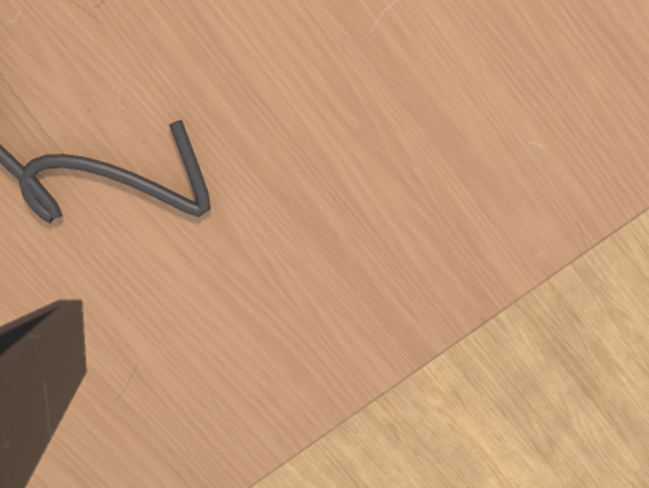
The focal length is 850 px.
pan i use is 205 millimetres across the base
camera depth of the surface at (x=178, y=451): 355 millimetres
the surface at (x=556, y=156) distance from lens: 317 millimetres
